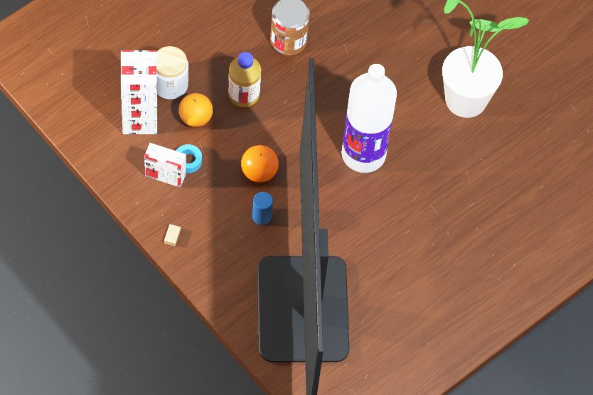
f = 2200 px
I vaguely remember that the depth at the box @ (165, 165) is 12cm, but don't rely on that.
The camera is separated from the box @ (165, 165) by 422cm.
